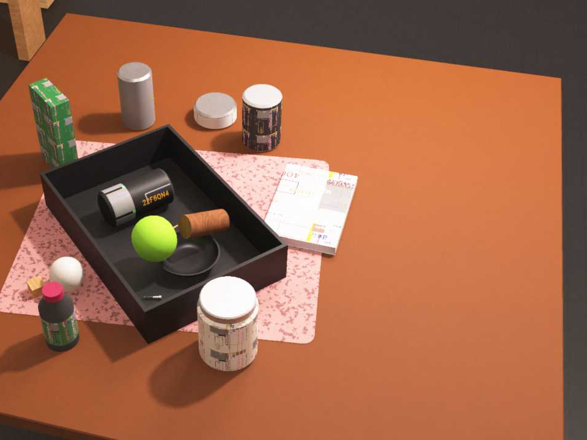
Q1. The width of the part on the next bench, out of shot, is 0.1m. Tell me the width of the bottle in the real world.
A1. approx. 0.05m

